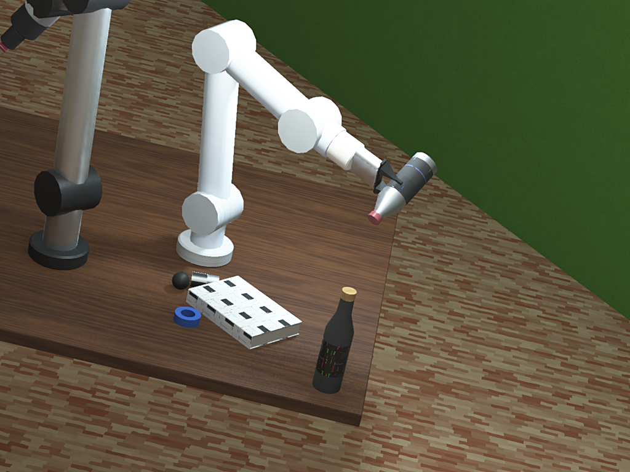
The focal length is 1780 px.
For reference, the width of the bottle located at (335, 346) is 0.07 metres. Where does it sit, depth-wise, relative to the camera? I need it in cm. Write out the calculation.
Actual size = 7.0 cm (from the question)
Opposite edges: (323, 336), (351, 343)
Apparent size = √((351 − 323)² + (343 − 336)²) = 29 px
Depth = focal length × actual size / apparent size = 1780 × 7.0 / 29 = 429.7 cm
